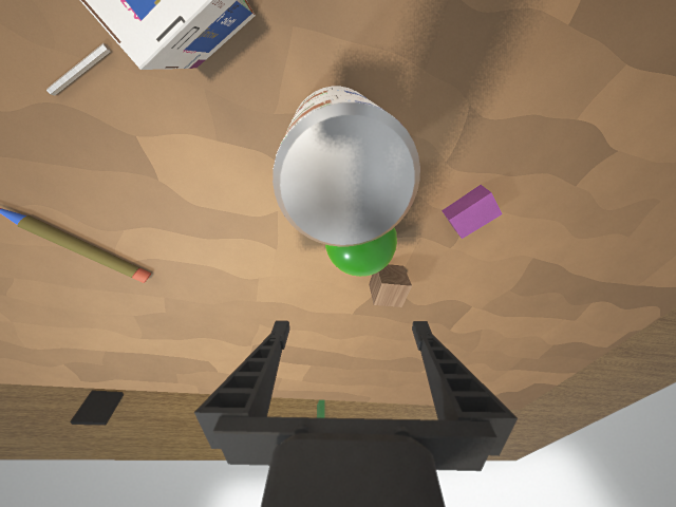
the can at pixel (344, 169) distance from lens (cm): 11.8
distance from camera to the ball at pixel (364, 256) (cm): 20.6
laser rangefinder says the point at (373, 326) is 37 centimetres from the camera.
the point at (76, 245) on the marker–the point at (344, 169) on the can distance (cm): 29
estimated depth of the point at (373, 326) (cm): 37
